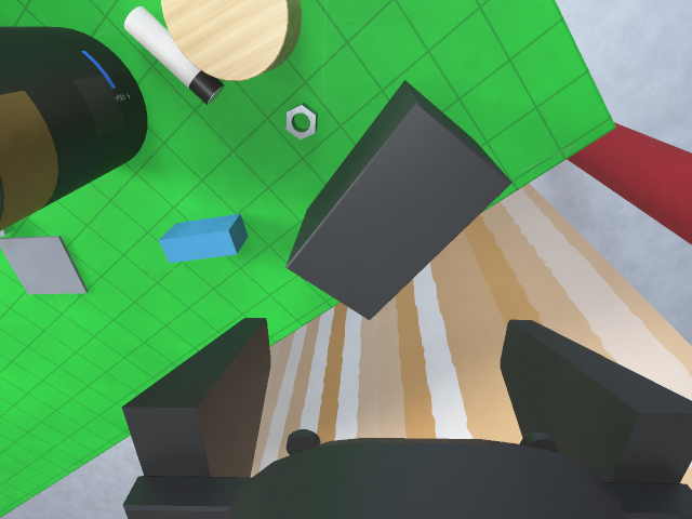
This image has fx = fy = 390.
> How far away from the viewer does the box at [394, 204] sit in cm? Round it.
17 centimetres
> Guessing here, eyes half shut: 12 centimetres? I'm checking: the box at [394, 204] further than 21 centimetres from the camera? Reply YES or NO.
NO
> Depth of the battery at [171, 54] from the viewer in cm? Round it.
19 centimetres
